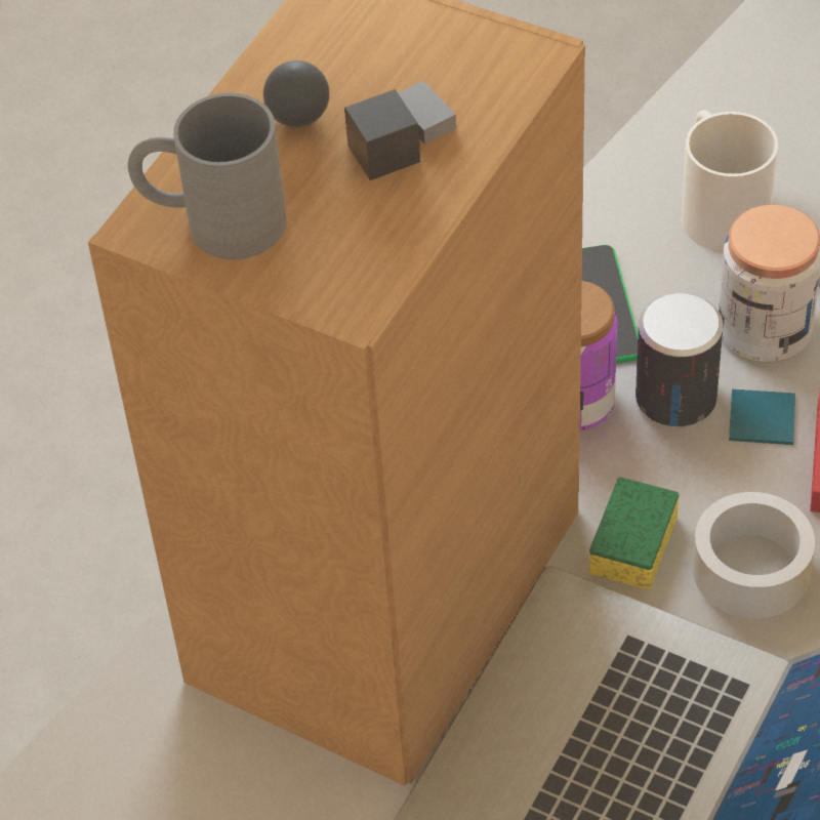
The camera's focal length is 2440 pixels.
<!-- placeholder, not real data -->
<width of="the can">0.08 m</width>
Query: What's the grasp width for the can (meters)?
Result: 0.07
